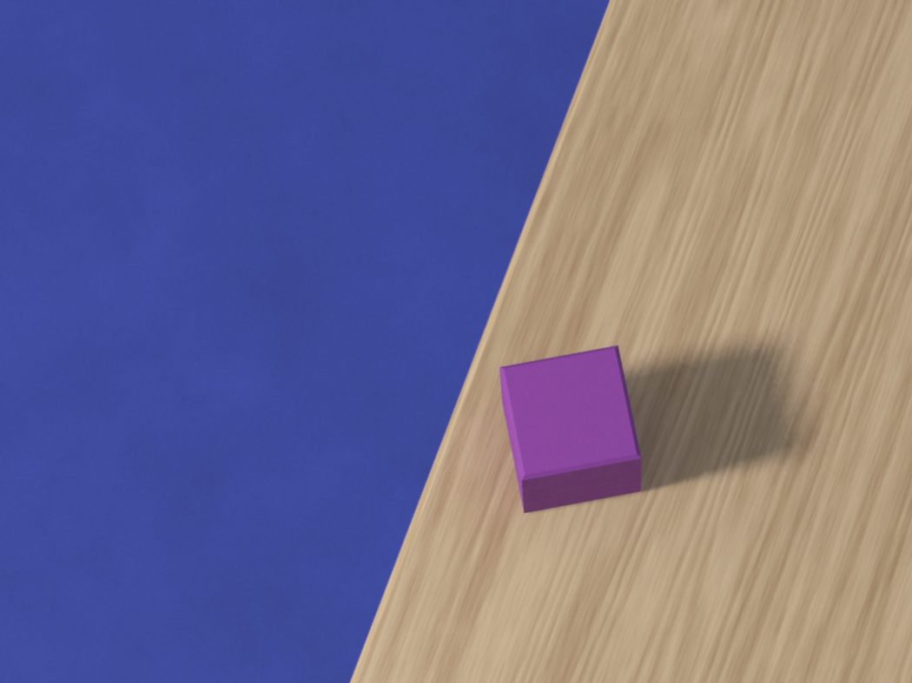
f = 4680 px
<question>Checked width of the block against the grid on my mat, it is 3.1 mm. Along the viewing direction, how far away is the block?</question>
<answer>about 117 cm</answer>
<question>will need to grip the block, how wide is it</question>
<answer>3.1 mm can't be right. It looks like about 3.1 cm.</answer>
